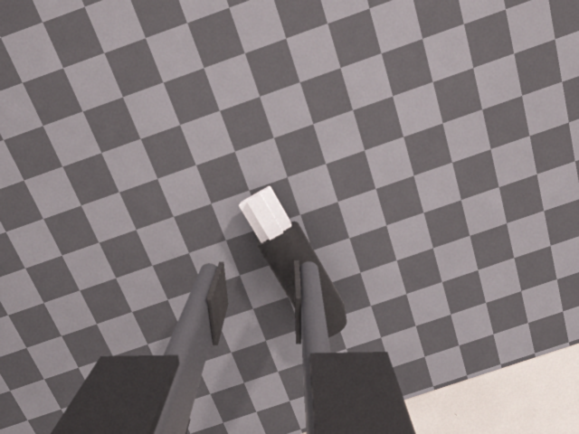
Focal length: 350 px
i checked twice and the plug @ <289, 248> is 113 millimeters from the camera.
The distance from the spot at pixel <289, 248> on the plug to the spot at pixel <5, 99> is 105 millimeters.
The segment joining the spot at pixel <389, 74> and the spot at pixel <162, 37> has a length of 76 millimeters.
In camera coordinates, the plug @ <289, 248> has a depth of 113 millimeters.
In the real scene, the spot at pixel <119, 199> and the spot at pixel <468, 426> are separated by 168 millimeters, point to point.
